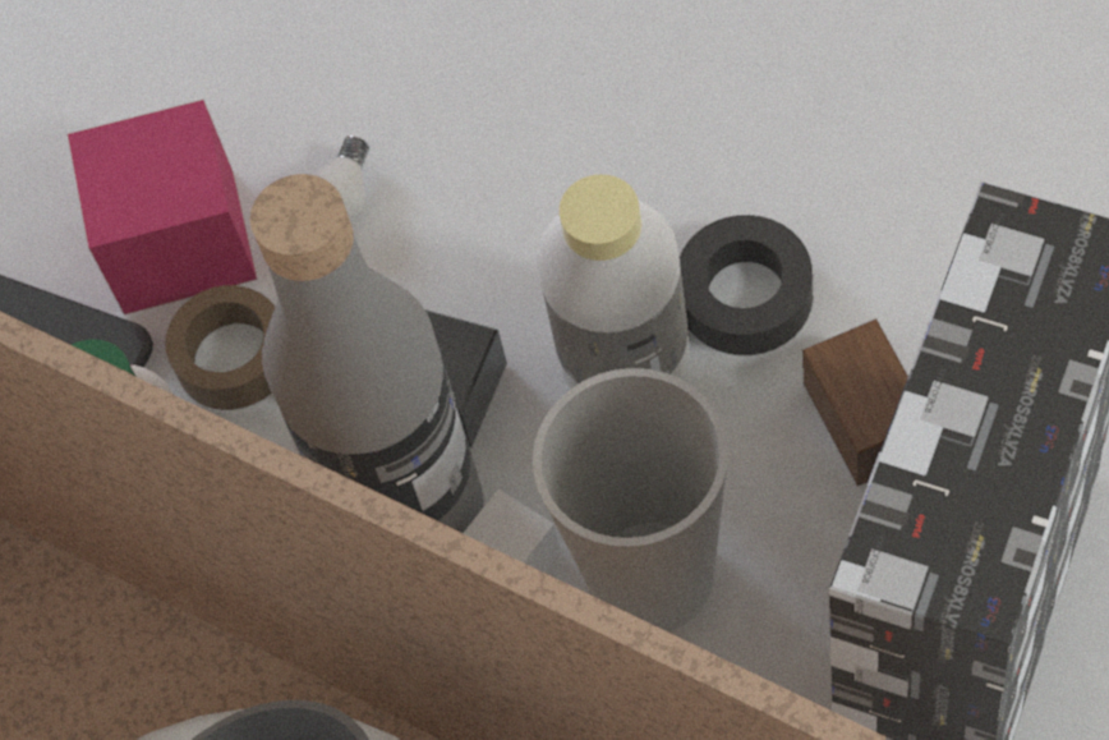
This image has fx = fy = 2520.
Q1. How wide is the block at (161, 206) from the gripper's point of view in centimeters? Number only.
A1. 6.1

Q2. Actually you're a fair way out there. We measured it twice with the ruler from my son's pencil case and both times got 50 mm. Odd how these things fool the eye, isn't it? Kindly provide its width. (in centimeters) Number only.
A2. 5

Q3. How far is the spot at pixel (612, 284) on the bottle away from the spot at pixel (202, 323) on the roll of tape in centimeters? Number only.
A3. 16.1

